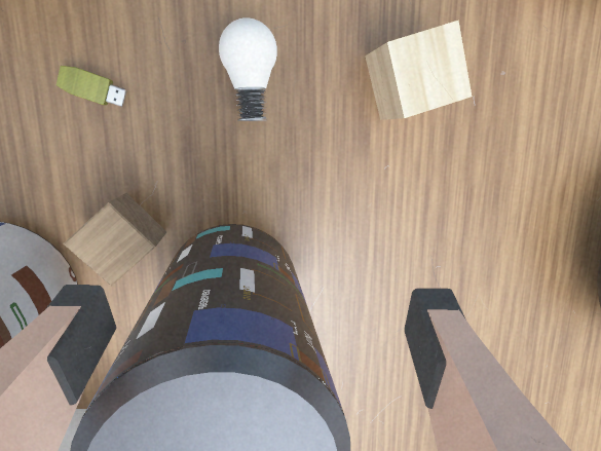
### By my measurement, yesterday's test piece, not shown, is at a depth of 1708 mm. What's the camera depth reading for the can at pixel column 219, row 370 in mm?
about 83 mm

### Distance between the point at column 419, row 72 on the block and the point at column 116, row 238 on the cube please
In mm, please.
about 146 mm

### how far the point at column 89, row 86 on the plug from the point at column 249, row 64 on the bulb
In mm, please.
about 72 mm

